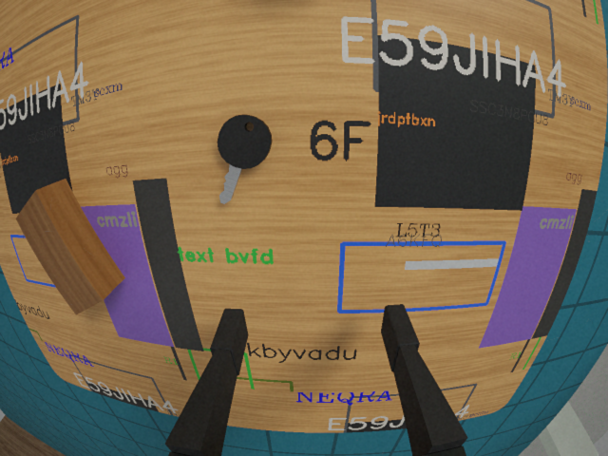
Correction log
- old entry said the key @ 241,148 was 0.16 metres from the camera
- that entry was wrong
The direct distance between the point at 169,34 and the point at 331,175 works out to 0.1 metres.
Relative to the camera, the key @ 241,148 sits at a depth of 0.121 metres.
